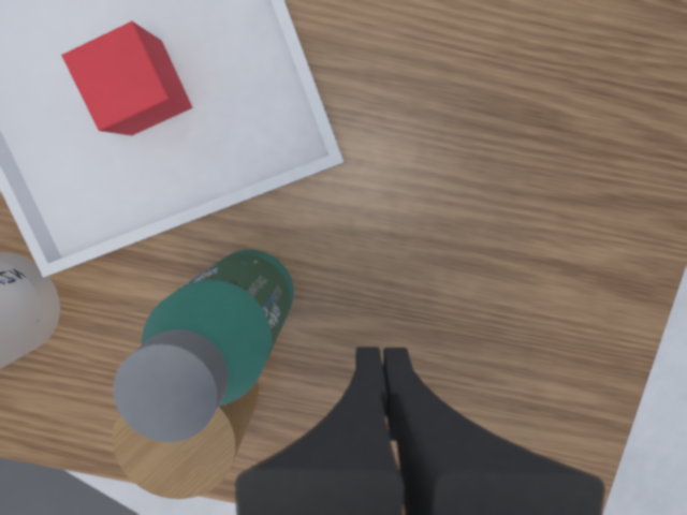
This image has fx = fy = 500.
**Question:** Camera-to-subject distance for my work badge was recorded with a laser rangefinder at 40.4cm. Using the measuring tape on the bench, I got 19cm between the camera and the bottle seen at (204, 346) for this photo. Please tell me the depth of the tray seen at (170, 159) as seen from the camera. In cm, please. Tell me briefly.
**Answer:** It's 31.6cm away.

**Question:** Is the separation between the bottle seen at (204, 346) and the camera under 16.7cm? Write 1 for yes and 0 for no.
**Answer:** 0

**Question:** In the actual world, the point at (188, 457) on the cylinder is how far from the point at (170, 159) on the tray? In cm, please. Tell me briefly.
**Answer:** It comes to 18cm.

